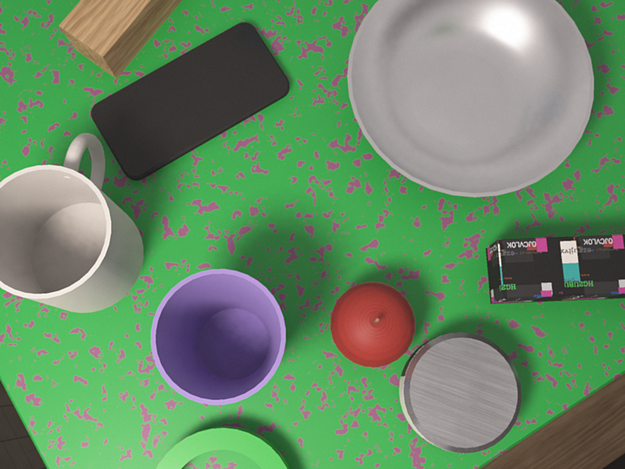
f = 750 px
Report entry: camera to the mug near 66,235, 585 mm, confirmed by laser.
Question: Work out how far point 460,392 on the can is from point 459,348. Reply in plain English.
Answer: 31 mm

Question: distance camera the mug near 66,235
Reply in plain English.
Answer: Using the given value, 585 mm.

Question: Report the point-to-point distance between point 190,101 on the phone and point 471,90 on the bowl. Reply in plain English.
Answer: I get 229 mm.

